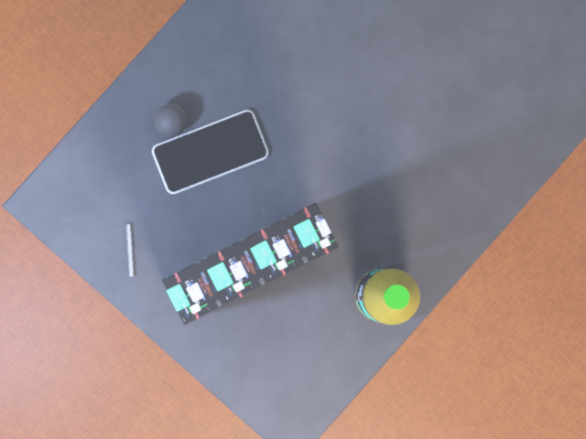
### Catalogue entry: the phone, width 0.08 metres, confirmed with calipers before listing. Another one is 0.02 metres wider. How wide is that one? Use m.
0.1 metres

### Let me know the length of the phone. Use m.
~0.17 metres

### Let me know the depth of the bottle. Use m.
~2.51 metres

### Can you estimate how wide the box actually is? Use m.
~0.07 metres

